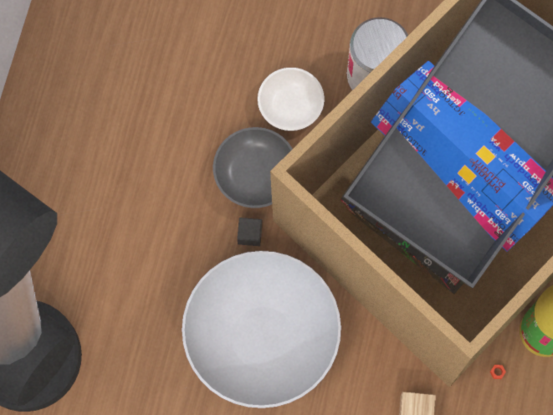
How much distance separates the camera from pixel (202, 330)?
About 1.74 m from the camera.
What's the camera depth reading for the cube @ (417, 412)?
1.7 m from the camera.
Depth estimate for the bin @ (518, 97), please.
About 1.62 m.
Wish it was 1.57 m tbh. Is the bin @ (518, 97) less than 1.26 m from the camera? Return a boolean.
False
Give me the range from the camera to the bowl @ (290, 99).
1.84 m, roughly.
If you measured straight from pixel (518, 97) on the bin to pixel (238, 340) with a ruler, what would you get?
Close to 0.45 m.
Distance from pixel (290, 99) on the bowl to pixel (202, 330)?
Looks like 0.32 m.
